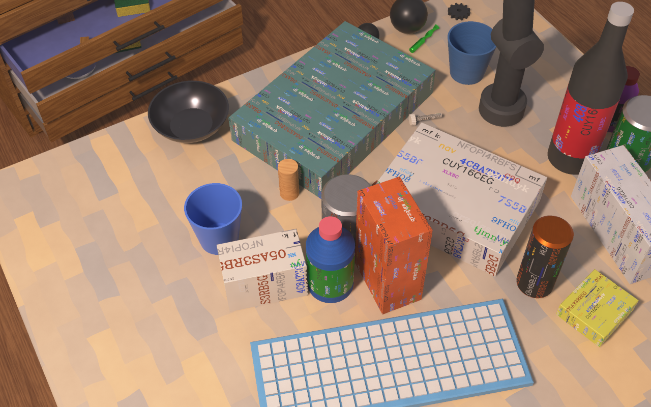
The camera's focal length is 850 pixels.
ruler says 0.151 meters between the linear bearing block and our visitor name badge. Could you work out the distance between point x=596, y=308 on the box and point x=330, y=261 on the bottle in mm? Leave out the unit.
374

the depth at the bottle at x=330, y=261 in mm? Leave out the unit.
1119

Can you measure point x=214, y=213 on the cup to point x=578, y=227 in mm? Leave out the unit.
548

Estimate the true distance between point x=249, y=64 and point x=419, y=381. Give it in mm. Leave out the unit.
1809

